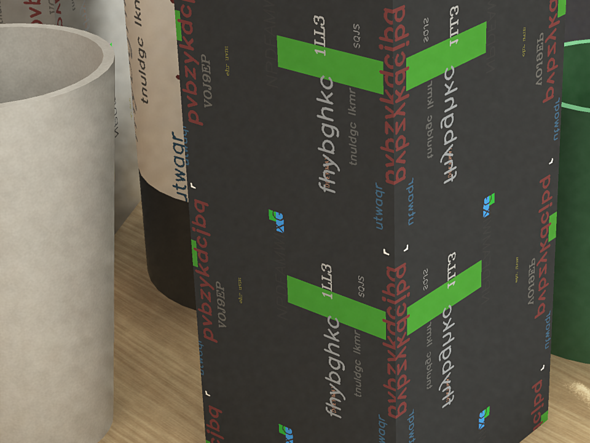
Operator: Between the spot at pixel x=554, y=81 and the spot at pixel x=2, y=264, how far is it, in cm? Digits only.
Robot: 15.1
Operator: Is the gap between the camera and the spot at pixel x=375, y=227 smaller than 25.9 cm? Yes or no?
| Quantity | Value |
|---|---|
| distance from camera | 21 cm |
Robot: yes
